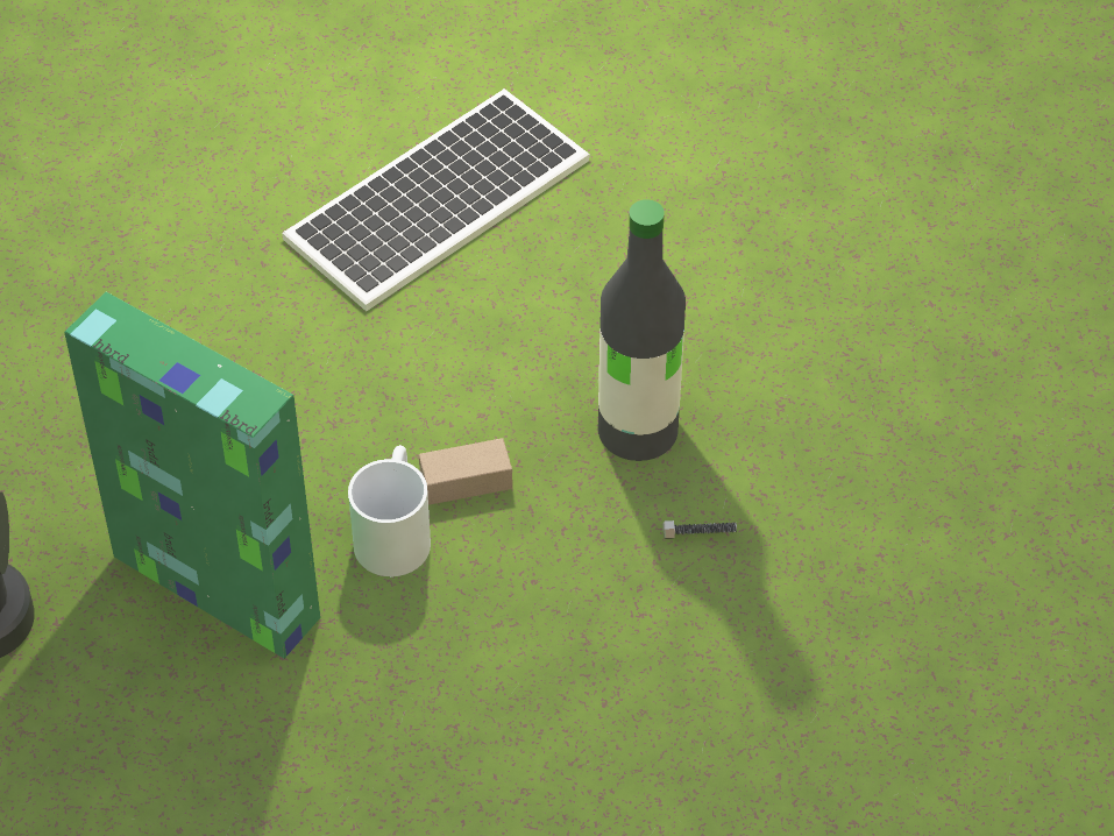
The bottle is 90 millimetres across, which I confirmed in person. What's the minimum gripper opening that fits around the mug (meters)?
Approximately 0.08 m

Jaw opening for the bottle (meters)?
0.09 m

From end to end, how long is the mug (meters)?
Approximately 0.13 m

